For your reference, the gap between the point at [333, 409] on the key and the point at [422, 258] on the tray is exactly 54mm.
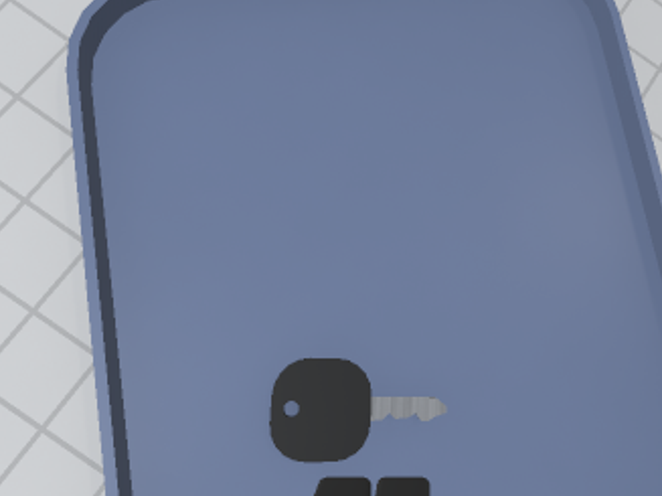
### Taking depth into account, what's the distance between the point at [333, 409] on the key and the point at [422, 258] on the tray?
The stated value is 54mm.

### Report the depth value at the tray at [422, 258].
208mm.

